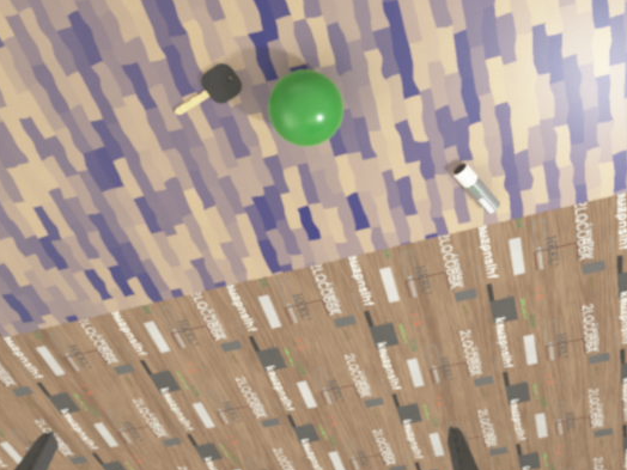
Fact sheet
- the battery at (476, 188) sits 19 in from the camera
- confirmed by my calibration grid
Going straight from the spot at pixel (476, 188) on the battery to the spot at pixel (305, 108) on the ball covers 6.6 in.
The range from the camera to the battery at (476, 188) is 19 in.
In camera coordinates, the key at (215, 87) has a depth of 18 in.
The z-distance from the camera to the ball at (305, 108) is 16.1 in.
